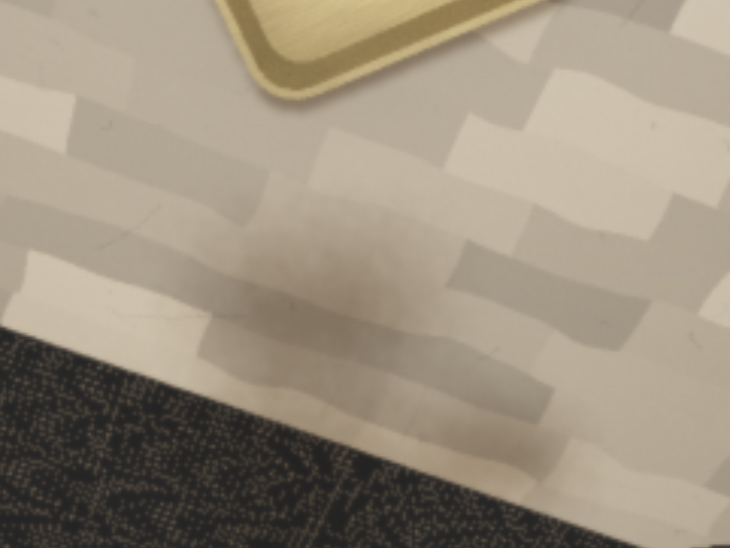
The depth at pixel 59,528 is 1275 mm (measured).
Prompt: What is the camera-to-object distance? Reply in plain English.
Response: I'll go with the given 1275 mm.

